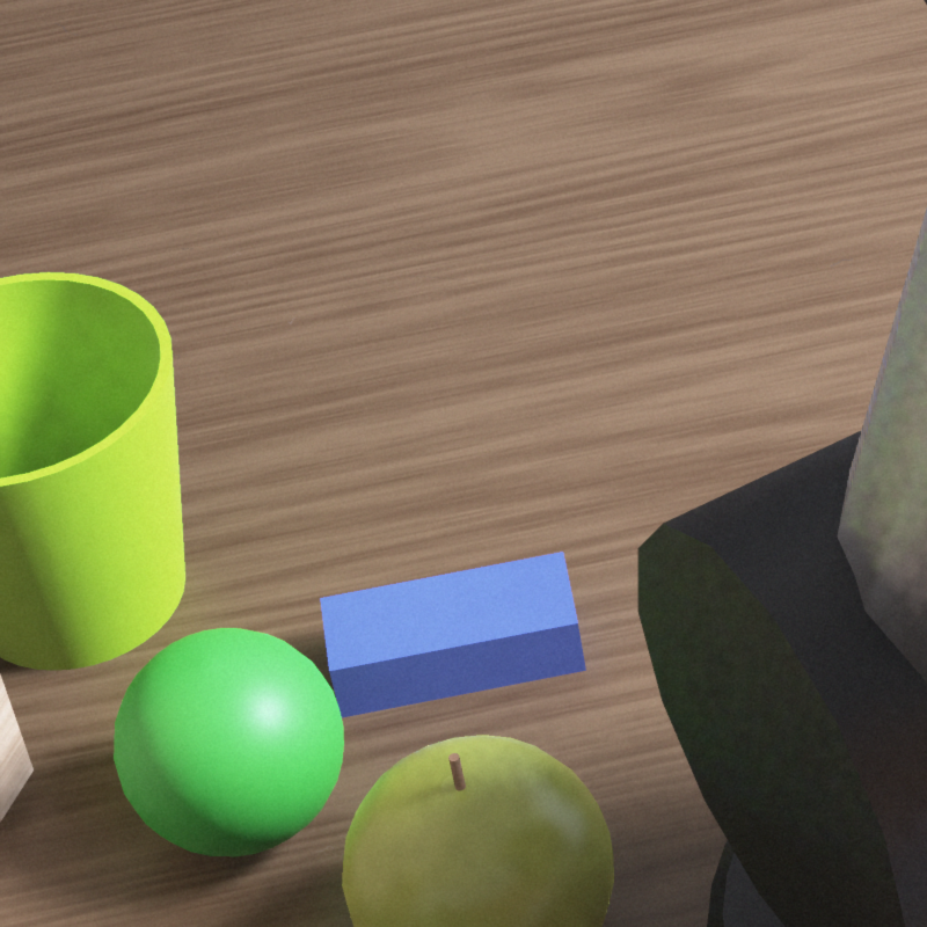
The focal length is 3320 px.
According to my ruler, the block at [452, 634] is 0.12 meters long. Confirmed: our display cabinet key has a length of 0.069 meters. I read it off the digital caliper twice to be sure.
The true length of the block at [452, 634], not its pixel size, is 0.12 meters.
